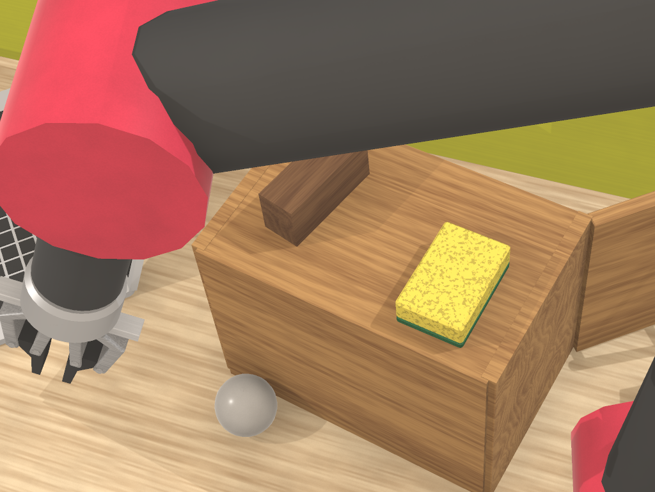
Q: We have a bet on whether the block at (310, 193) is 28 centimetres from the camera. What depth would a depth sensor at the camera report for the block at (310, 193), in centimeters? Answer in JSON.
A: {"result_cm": 98}
